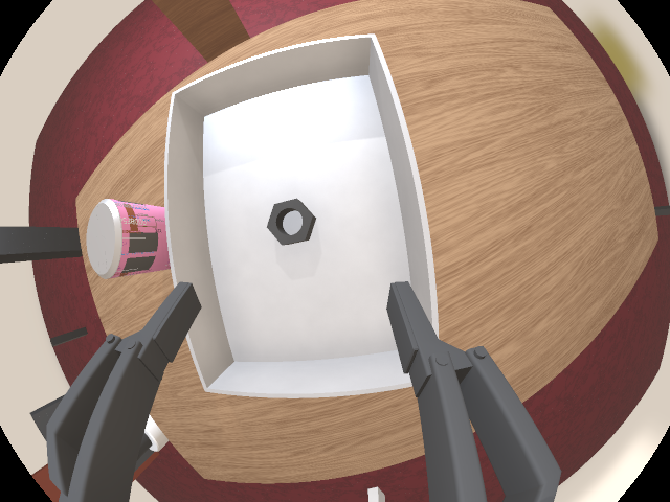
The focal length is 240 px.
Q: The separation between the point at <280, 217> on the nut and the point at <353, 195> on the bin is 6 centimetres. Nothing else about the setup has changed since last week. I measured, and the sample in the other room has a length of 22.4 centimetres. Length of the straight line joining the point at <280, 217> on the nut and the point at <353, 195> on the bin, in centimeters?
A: 6 centimetres
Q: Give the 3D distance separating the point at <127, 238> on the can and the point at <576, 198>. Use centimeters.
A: 41.3 centimetres
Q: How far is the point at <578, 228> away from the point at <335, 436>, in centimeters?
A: 35.8 centimetres
